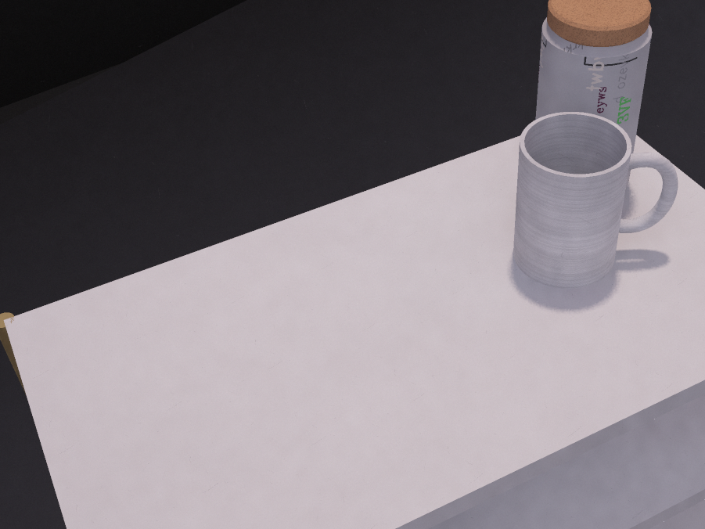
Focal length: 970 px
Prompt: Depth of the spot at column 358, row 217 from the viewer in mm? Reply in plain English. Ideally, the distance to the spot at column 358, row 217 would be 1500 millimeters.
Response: The range from the camera to the spot at column 358, row 217 is 727 millimeters.

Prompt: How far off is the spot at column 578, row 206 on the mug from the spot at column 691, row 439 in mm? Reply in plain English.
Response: In the real scene, the spot at column 578, row 206 on the mug and the spot at column 691, row 439 are separated by 237 millimeters, point to point.

